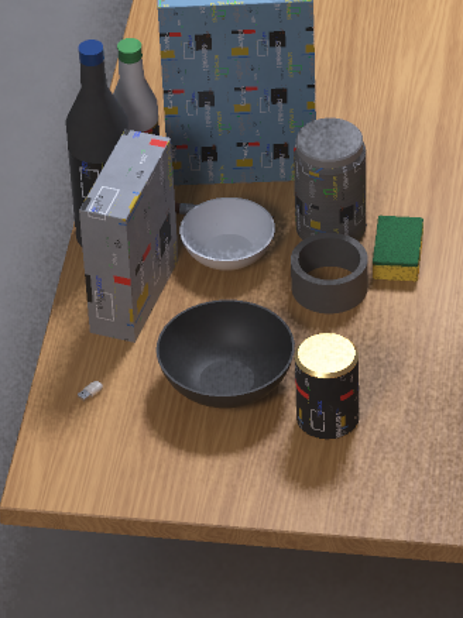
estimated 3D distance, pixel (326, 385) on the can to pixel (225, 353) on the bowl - 21cm.
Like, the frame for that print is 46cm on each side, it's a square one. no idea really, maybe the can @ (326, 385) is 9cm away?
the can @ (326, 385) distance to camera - 381cm.
